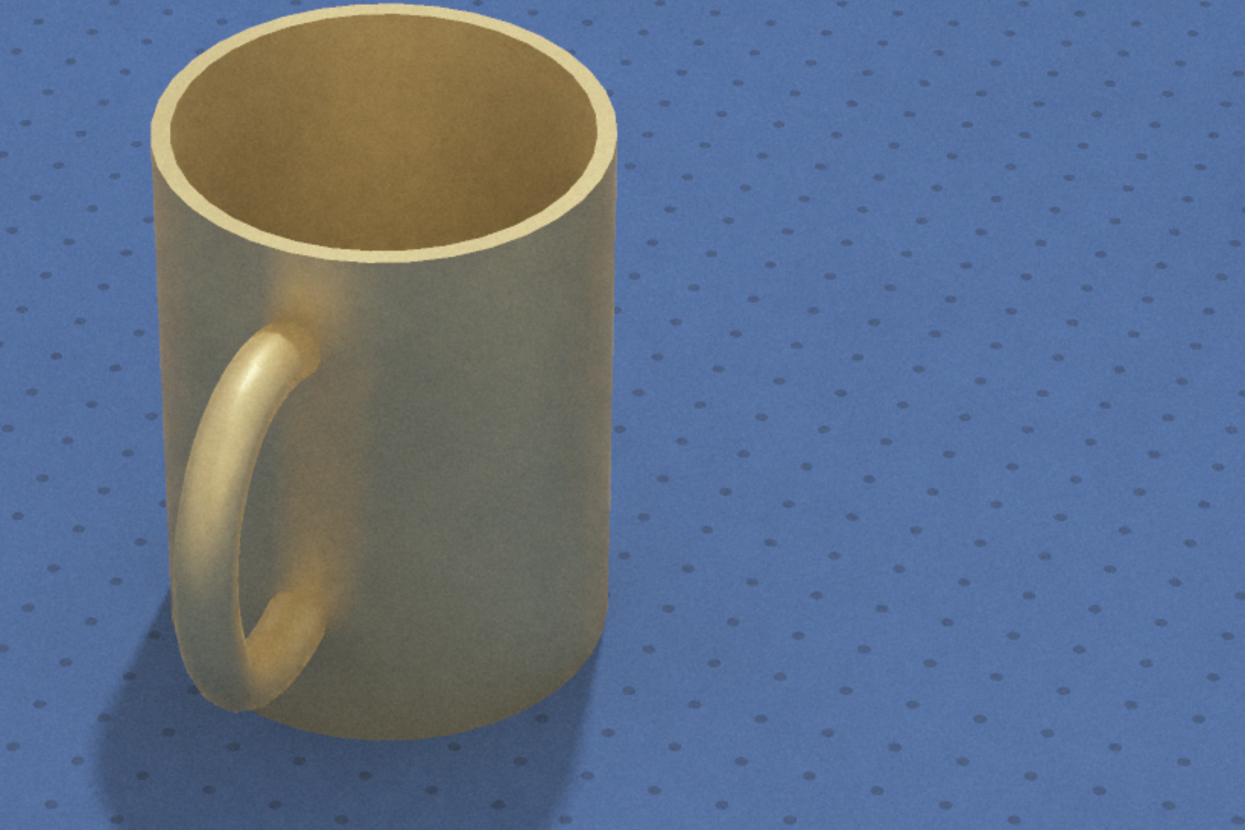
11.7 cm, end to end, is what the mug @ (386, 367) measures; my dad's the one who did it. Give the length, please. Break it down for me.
Real size = 11.7 cm (your figure)
There's nothing to calculate: the length is 11.7 cm.
